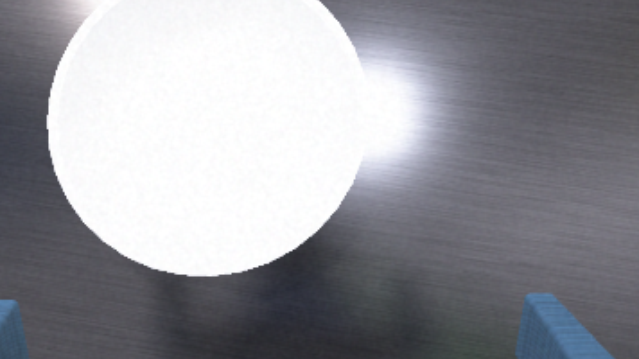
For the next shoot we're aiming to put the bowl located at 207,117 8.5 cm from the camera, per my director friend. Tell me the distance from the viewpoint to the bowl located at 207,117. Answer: approximately 17 cm
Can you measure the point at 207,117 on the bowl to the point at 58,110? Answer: approximately 4.3 cm
